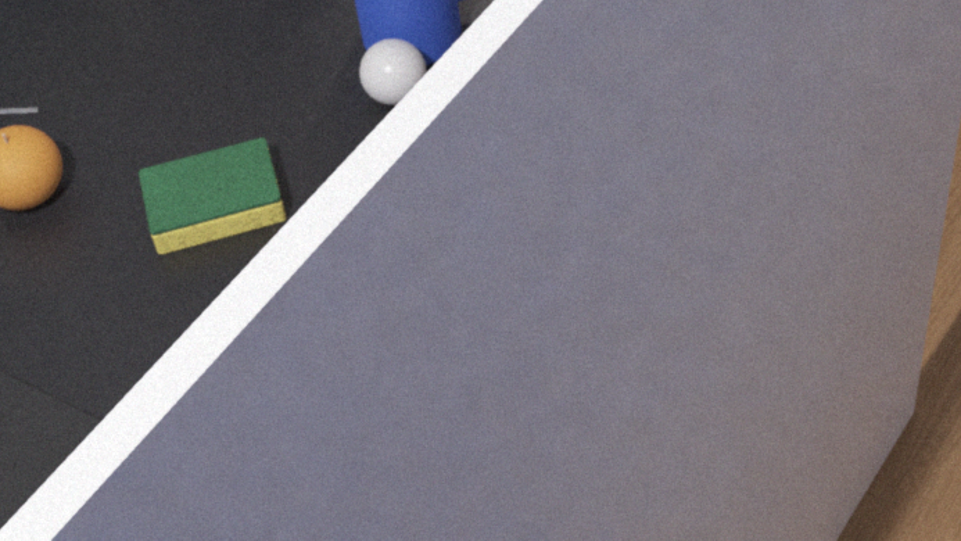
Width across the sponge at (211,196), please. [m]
0.07

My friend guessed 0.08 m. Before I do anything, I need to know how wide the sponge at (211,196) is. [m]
0.07

